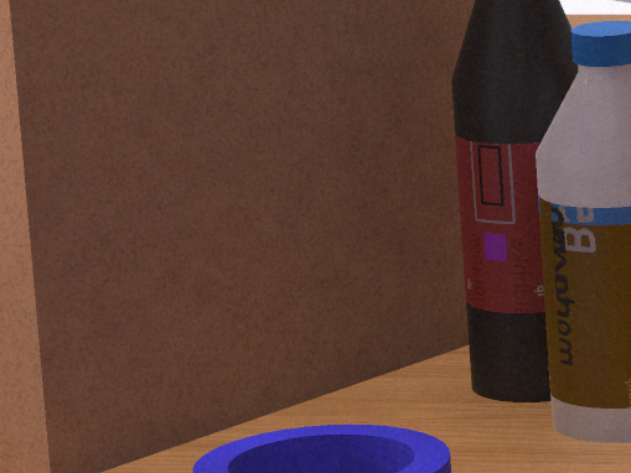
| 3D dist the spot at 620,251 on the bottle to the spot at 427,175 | 0.2 m |
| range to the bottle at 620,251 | 2.2 m |
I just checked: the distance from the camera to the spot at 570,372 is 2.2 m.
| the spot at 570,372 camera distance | 2.2 m |
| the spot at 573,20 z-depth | 3 m |
